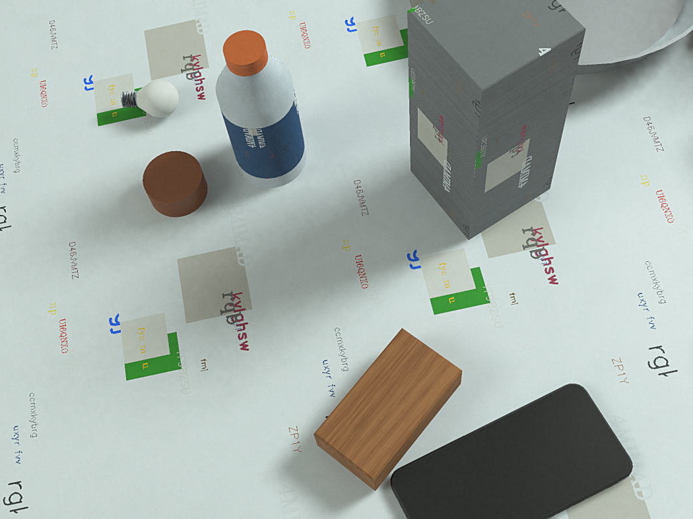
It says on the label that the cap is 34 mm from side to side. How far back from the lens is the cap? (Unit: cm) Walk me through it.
True size = 3.4 cm (your figure)
Edges: (147, 194), (203, 173)
Size in the image = sqrt((203 - 147)**2 + (194 - 173)**2) = 60 px
Focal length ~ 1000 px
Depth = focal length * true size / size in the image = 1000 * 3.4 / 60 = 56.7 cm
